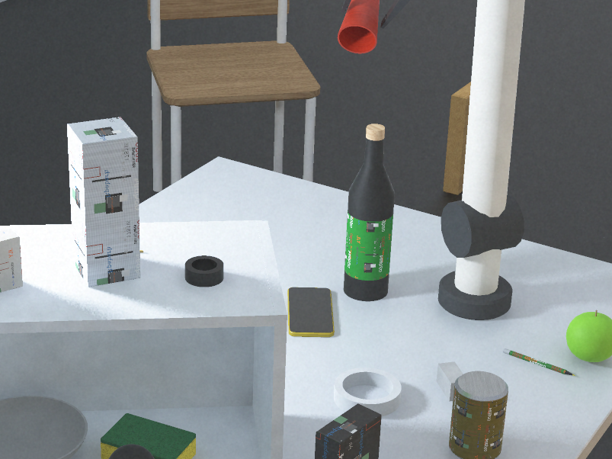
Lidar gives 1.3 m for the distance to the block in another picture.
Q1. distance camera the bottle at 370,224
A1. 2.3 m

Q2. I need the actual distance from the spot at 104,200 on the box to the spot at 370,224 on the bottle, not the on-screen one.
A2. 0.7 m

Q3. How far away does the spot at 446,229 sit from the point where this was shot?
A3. 2.3 m

